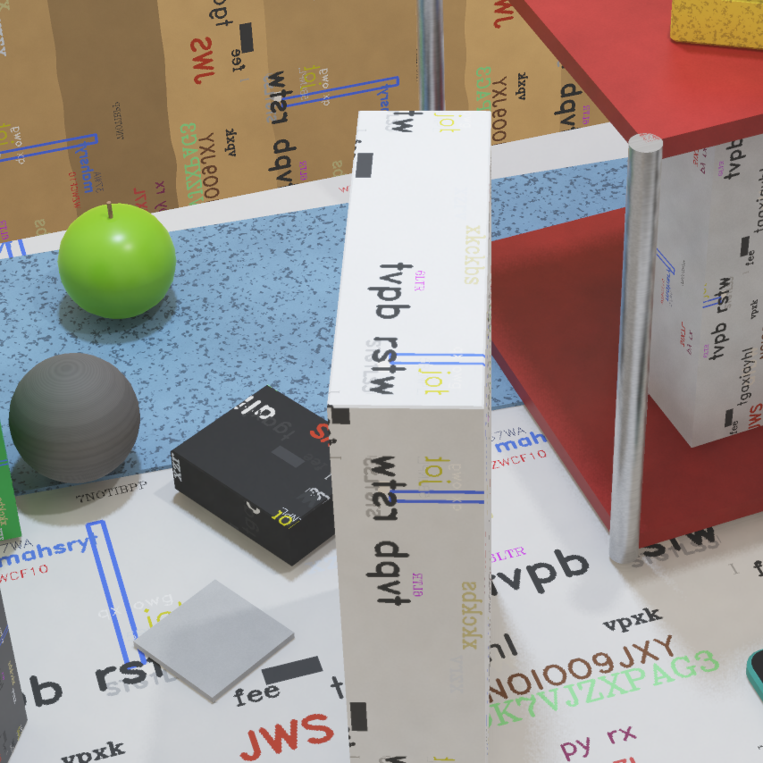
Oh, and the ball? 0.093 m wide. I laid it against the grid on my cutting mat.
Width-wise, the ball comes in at 0.093 m.
